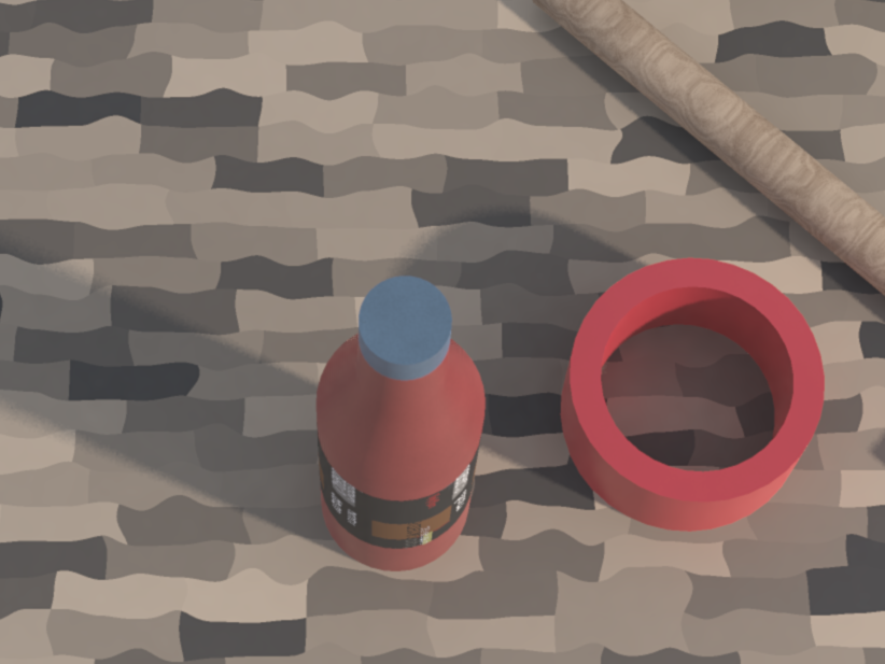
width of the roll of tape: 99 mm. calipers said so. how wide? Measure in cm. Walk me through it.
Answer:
Real size ≈ 9.9 cm (as stated)
So the width is 9.9 cm.
